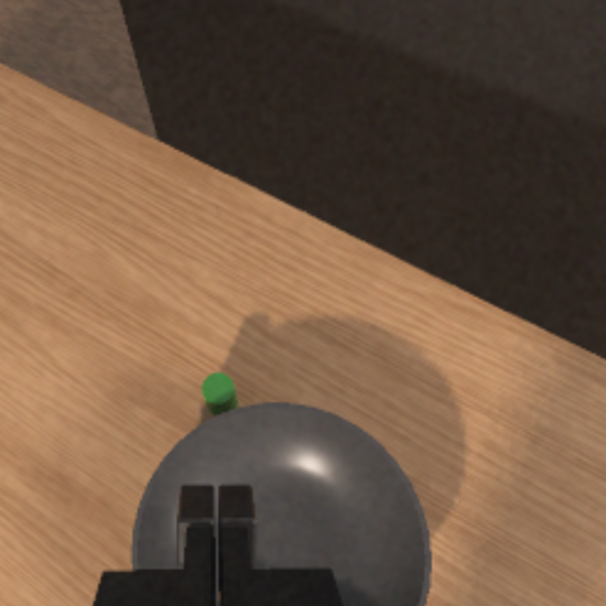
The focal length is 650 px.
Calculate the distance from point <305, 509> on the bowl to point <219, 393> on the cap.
7.8 centimeters.
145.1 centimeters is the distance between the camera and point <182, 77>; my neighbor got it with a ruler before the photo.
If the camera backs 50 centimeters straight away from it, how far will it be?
195.1 centimeters.
